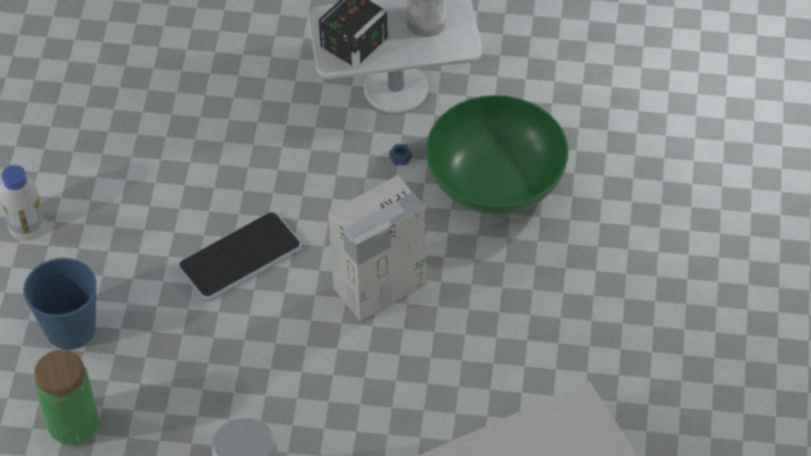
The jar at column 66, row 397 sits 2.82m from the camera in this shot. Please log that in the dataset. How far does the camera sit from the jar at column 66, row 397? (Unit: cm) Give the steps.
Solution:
Distance = 282.0 cm, as given
No estimate is needed, so the answer is 282.0 cm.
